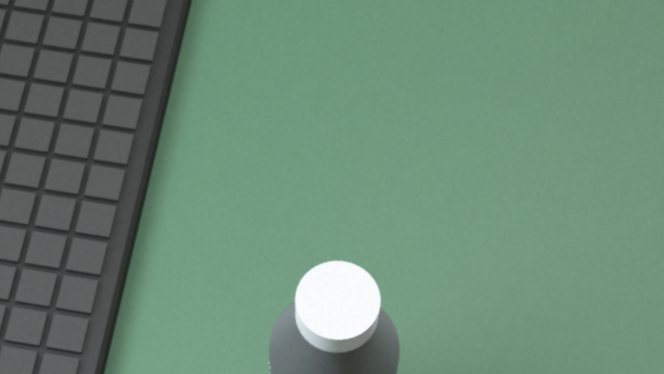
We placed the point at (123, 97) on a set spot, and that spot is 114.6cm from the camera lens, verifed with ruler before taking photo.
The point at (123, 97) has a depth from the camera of 114.6cm.
